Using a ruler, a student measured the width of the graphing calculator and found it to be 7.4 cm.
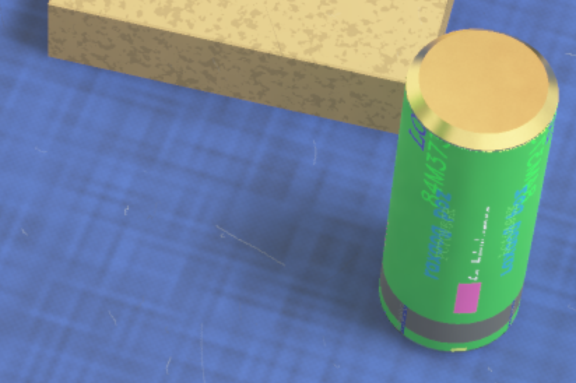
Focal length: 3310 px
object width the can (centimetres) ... 5.2
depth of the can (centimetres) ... 114.4
